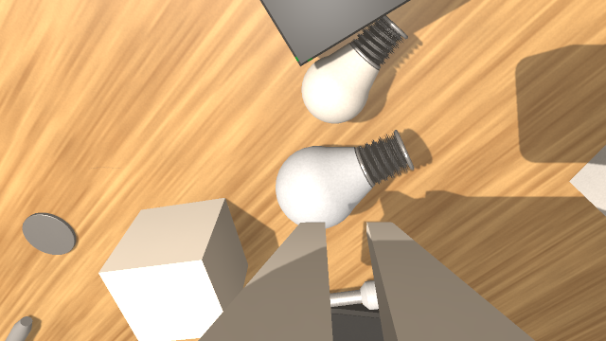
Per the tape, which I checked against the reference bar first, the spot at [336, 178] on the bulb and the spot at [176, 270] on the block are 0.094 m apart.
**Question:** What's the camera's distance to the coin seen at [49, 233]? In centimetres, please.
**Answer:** 26.5 cm

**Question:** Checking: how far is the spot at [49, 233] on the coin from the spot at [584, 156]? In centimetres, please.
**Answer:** 33.3 cm

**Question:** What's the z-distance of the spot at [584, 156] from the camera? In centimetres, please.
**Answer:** 22.6 cm

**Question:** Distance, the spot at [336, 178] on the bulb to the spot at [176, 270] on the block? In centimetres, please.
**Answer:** 9.4 cm

